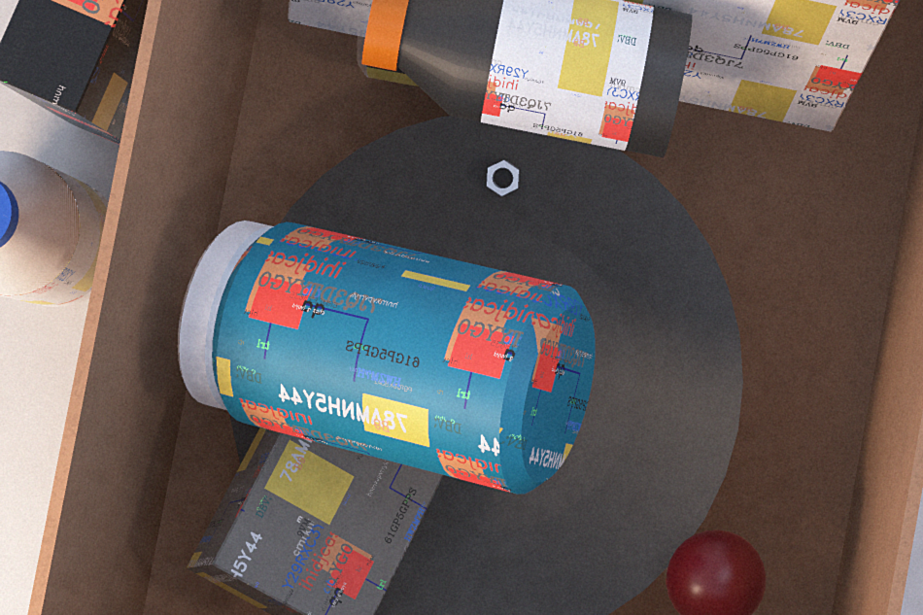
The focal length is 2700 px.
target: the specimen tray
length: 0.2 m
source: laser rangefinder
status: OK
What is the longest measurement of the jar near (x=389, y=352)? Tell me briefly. The overall length of the jar near (x=389, y=352) works out to 0.16 m.
